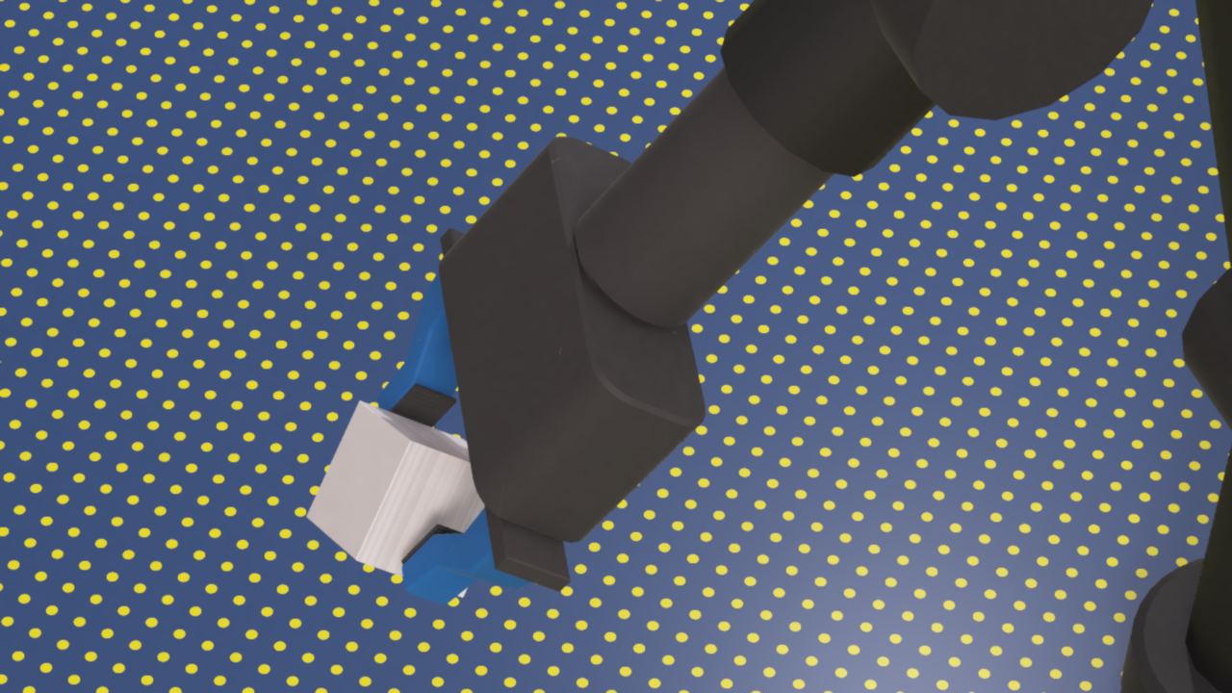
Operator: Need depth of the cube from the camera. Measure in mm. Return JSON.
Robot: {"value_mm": 1077}
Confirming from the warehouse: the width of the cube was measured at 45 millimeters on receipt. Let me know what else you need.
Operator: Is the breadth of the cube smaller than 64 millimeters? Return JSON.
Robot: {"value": true}
